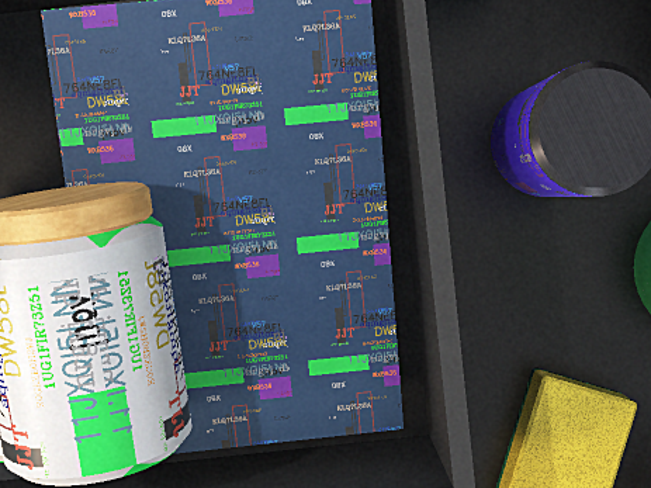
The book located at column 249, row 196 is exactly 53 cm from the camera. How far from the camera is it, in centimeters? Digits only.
53

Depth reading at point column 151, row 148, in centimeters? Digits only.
52.2

